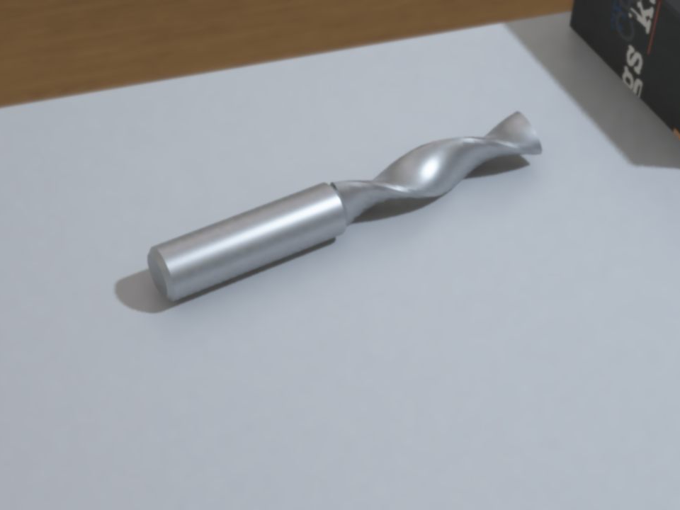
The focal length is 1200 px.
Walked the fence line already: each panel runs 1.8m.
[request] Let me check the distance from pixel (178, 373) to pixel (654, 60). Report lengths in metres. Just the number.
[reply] 0.147
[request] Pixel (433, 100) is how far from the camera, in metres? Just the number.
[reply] 0.316
